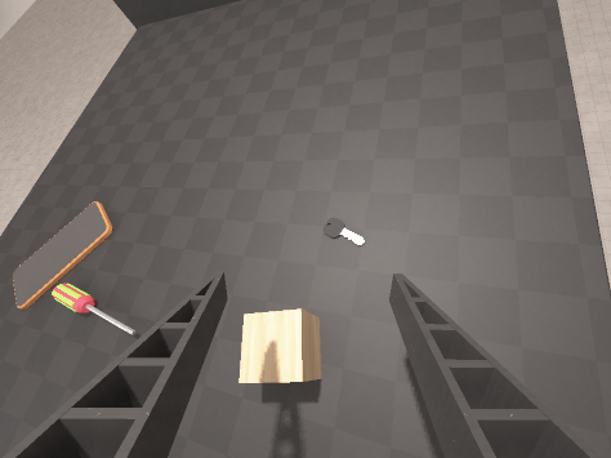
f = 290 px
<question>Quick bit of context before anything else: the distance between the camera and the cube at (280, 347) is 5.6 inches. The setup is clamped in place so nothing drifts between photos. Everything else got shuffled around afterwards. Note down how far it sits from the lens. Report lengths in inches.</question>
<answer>The stated value is 5.6 inches.</answer>
